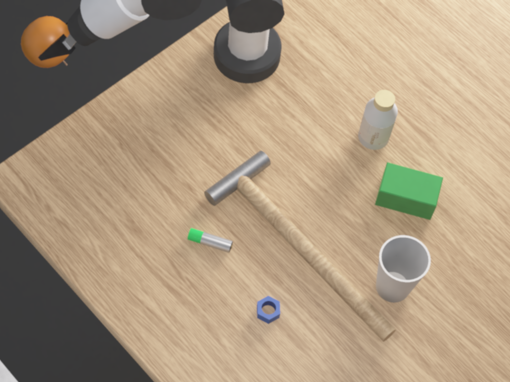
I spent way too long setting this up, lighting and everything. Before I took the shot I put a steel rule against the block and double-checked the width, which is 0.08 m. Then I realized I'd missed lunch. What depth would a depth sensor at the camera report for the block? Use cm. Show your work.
True span = 8.0 cm (from the question)
Endpoints: (380, 183), (437, 199)
Apparent span = √((437 − 380)² + (199 − 183)²) = 59 px
Focal length ≈ 1110 px
Distance from the camera = focal length × true span / apparent span = 1110 × 8.0 / 59 = 150.5 cm
